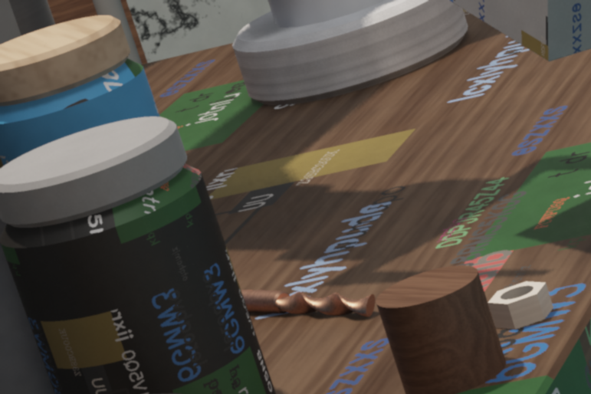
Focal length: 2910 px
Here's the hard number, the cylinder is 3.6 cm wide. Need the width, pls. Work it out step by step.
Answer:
Actual size ≈ 3.6 cm, as given
Answer: 3.6 cm
